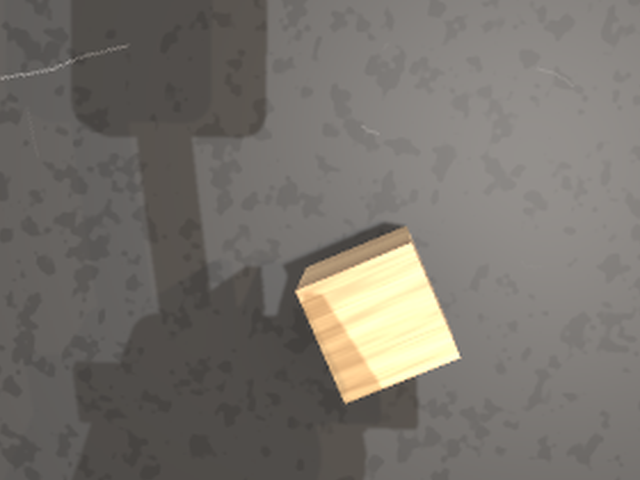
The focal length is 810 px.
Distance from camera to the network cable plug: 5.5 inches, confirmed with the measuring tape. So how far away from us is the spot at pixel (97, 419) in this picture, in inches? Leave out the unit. 10.7
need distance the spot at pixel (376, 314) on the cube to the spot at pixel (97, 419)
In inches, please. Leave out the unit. 4.2
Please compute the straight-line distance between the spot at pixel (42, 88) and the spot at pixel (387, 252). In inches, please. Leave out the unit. 4.9
